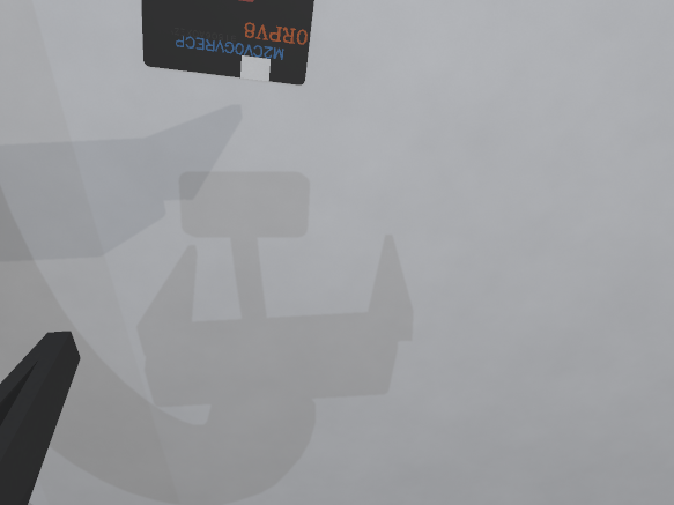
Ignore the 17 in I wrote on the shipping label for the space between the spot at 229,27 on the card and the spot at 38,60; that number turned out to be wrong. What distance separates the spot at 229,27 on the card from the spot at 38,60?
Estimated: 4.1 in.
